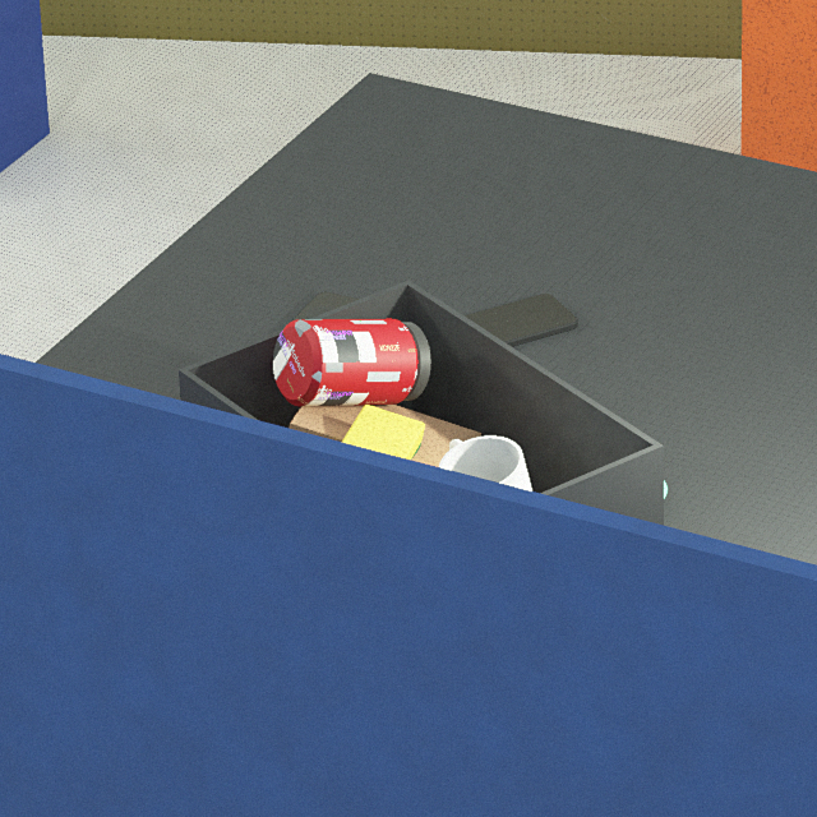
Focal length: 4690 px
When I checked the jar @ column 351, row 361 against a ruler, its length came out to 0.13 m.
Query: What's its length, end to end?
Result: 0.13 m
